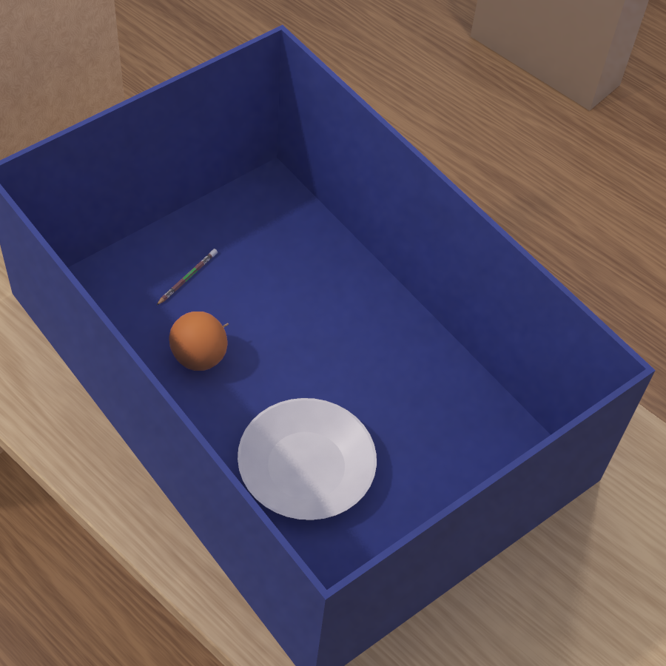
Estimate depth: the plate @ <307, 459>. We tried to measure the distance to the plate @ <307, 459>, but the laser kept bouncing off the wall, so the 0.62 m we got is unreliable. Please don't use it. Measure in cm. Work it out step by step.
True size ~ 15.1 cm
Edges: (237, 459), (376, 459)
Size in the image = 376 - 237 = 139 px
Focal length ~ 1230 px
Depth = focal length * true size / size in the image = 1230 * 15.1 / 139 = 133.6 cm
